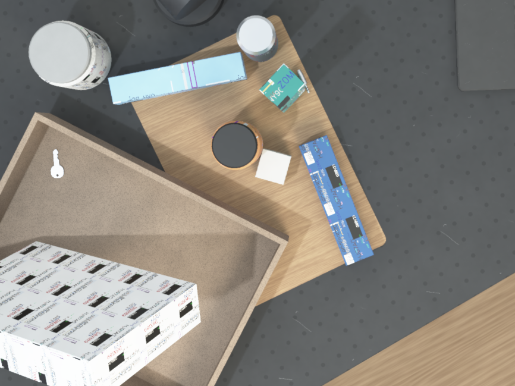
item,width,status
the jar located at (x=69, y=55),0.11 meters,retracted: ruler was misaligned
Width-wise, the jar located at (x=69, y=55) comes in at 0.09 meters.
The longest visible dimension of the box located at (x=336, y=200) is 0.19 meters.
